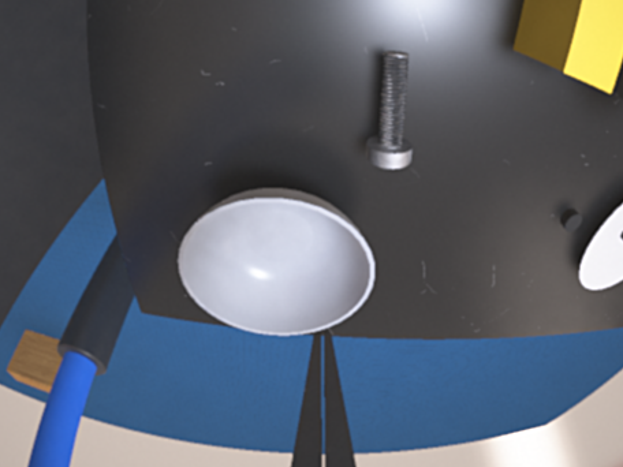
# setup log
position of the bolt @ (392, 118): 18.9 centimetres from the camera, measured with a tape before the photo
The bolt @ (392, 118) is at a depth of 18.9 centimetres.
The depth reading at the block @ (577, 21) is 11.1 centimetres.
